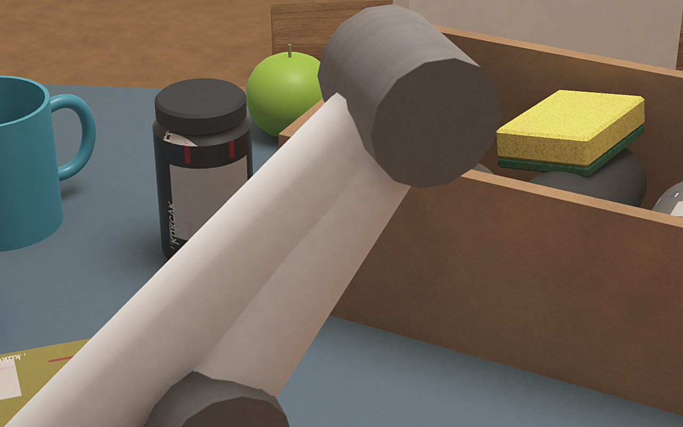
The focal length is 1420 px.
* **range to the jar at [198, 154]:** 893 millimeters
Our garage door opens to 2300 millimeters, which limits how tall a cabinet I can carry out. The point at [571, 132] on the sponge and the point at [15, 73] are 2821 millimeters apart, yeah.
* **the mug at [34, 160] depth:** 1044 millimeters
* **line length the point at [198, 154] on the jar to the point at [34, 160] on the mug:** 142 millimeters
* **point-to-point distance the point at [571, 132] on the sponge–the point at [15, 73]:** 2821 millimeters
